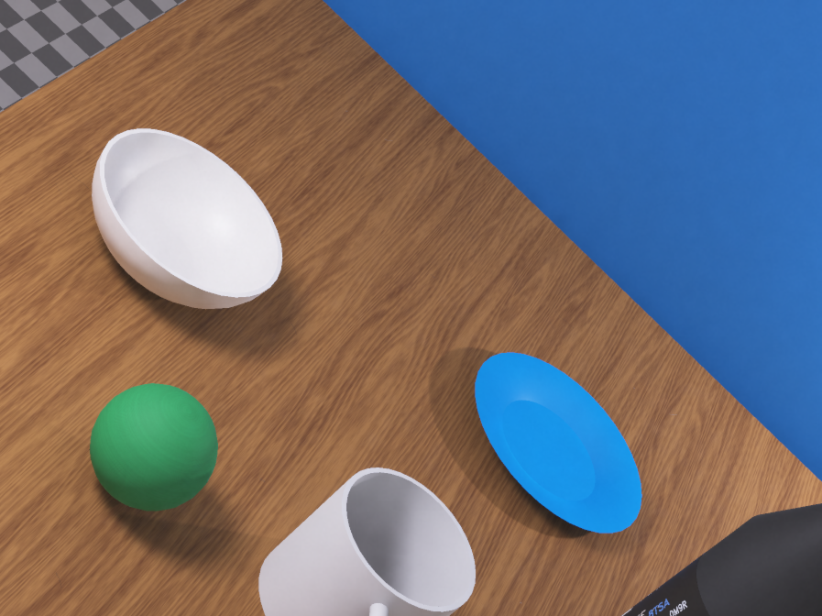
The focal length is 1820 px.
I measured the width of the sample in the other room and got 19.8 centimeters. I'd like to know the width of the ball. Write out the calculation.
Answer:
Distance ≈ 93.5 cm
Edge pixels: (108, 402), (198, 492)
Size in pixels = √((198 − 108)² + (492 − 402)²) = 127 px
Physical size = distance × size in pixels ÷ focal length = 93.5 × 127 ÷ 1820 = 6.5 cm
